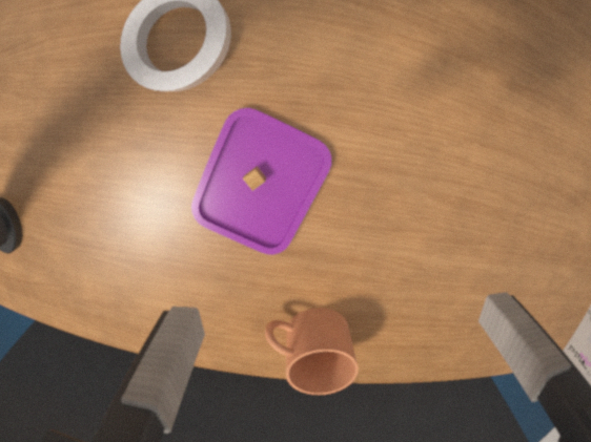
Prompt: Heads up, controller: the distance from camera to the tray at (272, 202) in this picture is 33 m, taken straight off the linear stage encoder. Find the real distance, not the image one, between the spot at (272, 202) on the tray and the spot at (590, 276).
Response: About 61.8 cm

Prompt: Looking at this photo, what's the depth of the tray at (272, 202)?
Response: 33 m can't be right. It looks like about 33 cm.

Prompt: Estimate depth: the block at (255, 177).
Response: About 30.3 cm

